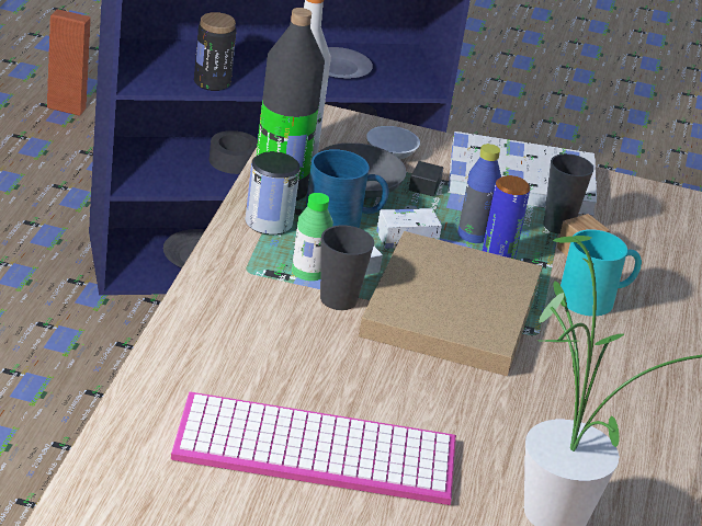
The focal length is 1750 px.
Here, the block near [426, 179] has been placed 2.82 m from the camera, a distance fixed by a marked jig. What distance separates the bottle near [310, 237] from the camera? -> Depth: 2.54 m.
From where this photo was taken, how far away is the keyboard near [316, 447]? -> Depth: 2.25 m.
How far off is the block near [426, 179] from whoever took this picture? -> It's 2.82 m, as stated.
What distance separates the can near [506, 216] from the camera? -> The camera is 2.64 m from the can near [506, 216].
